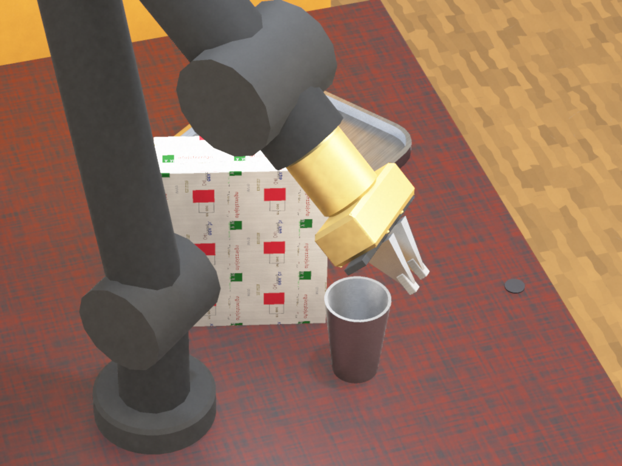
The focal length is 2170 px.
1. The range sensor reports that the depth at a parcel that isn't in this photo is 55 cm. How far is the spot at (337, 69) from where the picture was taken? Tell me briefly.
Approximately 258 cm.
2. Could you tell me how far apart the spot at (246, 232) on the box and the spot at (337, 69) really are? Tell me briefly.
Roughly 47 cm.
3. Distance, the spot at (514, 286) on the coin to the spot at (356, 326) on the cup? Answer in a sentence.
It comes to 25 cm.
